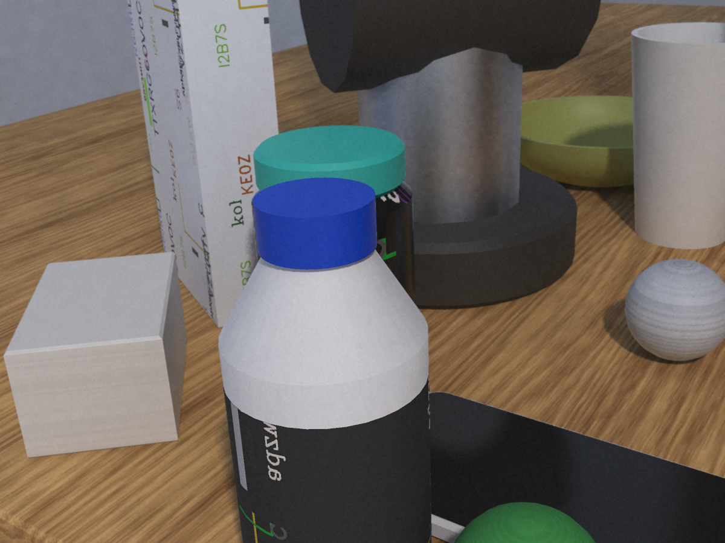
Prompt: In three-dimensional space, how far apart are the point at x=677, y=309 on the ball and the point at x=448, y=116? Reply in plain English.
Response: About 14 centimetres.

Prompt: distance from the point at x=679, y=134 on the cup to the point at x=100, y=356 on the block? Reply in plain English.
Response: I'd say 31 centimetres.

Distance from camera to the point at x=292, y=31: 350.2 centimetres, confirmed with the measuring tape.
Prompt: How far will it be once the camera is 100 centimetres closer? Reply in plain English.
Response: It works out to 250.2 centimetres.

